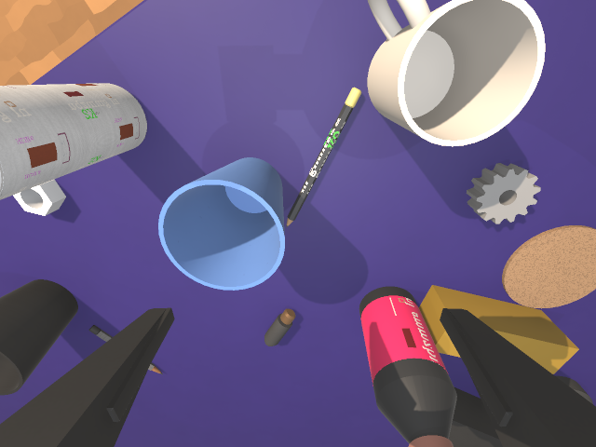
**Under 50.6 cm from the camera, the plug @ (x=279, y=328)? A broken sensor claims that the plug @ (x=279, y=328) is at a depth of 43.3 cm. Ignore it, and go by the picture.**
yep

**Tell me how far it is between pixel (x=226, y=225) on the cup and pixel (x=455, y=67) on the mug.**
21.4 cm

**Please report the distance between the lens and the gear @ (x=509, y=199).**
24.2 cm

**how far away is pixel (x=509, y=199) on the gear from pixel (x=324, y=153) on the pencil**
16.3 cm

